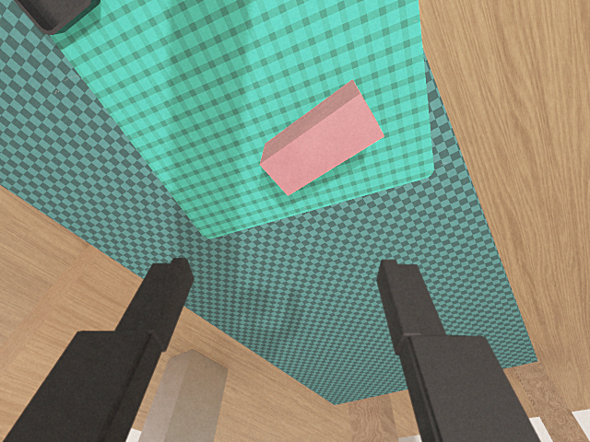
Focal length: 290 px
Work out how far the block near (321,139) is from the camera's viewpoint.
Around 0.351m.

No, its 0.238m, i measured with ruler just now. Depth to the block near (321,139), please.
Depth: 0.238m.

